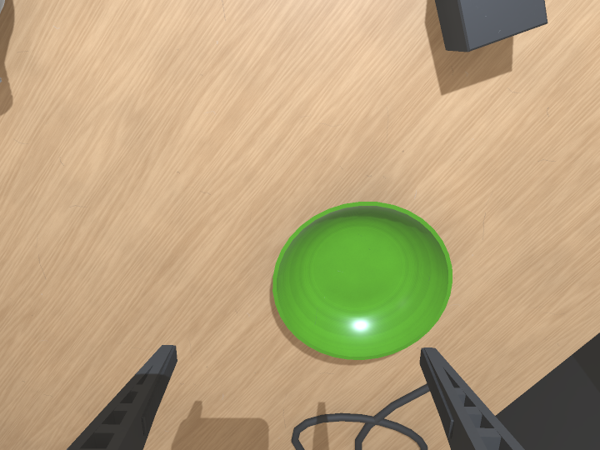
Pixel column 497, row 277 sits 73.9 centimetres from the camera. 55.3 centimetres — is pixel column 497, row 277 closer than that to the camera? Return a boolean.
false
